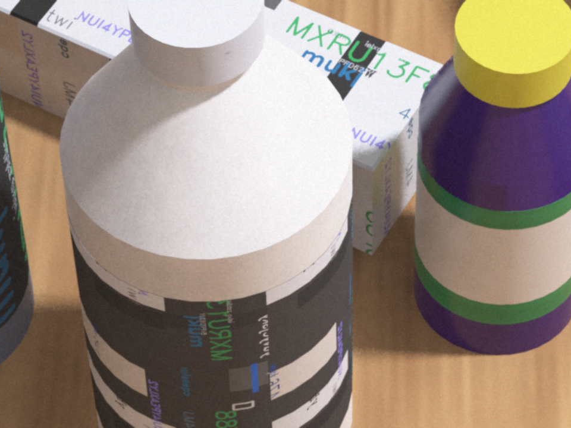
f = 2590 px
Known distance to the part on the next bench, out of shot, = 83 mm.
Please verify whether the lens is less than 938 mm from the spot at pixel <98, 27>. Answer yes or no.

yes

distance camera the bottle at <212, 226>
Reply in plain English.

Around 586 mm.

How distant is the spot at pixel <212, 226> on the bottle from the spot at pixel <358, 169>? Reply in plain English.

Around 124 mm, point to point.

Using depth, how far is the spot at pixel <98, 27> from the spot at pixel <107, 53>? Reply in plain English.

It's about 10 mm.

